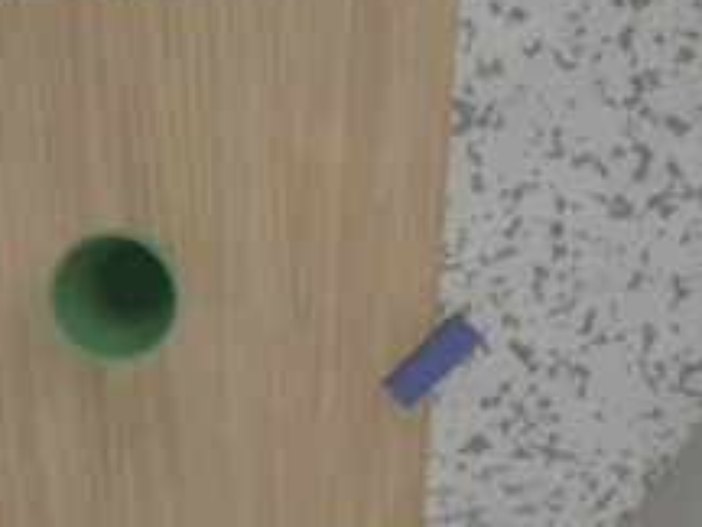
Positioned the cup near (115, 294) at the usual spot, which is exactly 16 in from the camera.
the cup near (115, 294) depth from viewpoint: 16 in
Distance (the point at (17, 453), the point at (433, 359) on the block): 11.2 in
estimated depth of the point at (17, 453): 16.1 in
